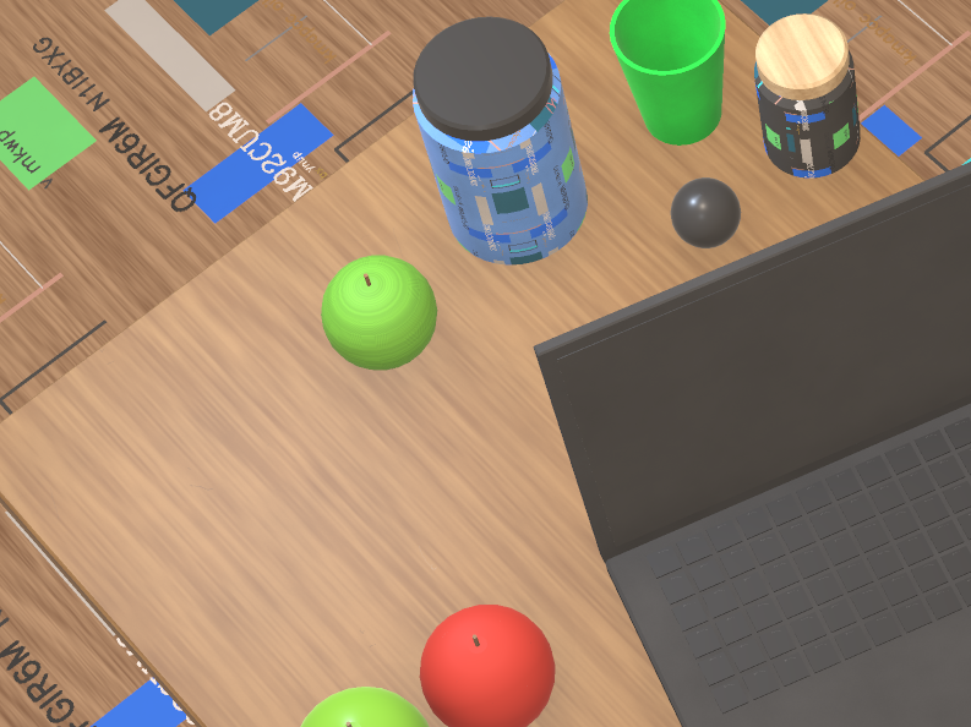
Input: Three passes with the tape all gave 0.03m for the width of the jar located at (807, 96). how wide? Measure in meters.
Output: 0.03m.
